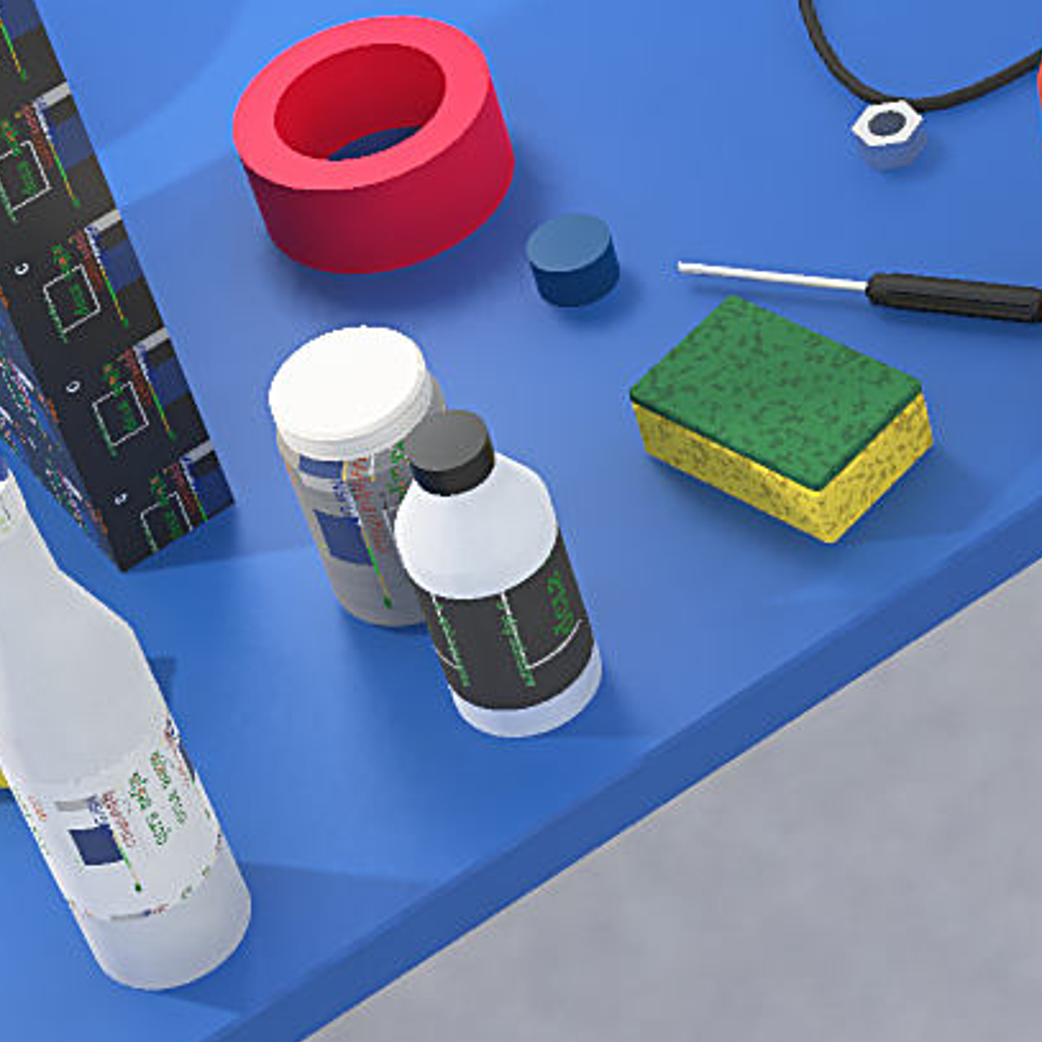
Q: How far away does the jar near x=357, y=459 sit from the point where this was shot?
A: 4.5 feet
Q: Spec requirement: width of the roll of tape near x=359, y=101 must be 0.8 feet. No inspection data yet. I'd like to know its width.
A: 0.4 feet
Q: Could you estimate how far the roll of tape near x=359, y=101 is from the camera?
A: 5.4 feet
